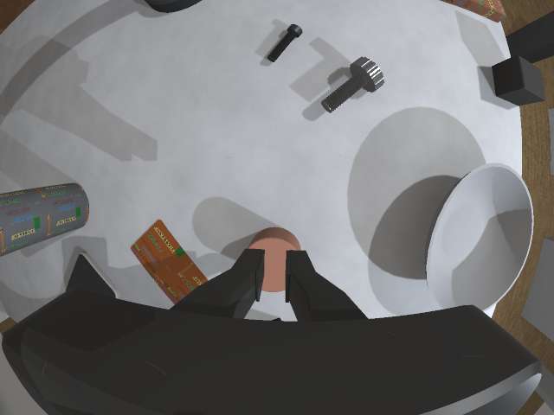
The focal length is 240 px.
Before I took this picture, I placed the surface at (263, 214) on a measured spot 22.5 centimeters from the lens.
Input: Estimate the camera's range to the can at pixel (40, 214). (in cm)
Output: 15.9 cm
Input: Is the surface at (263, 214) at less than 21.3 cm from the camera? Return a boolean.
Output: false
